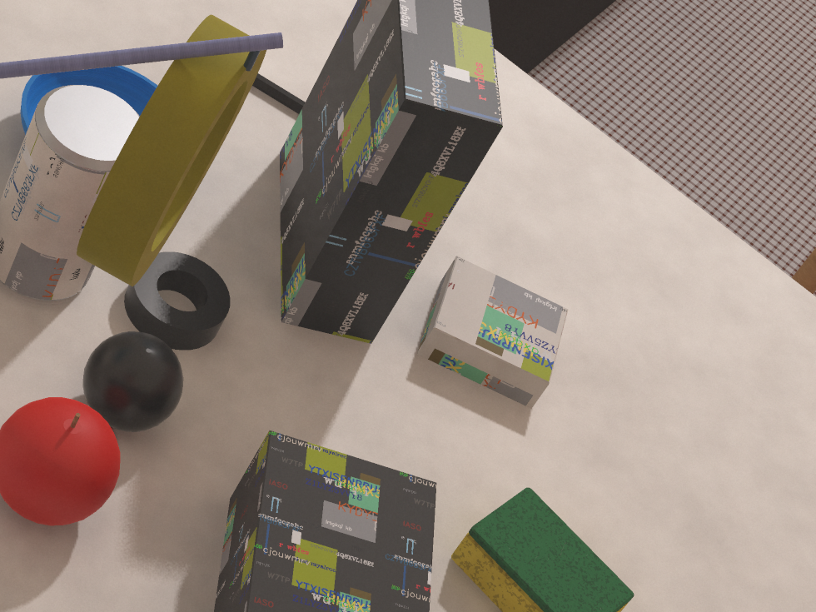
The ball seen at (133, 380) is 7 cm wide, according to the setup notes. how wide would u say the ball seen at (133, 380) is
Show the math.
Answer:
True size = 7.0 cm (as stated)
No estimate is needed, so the answer is 7.0 cm.
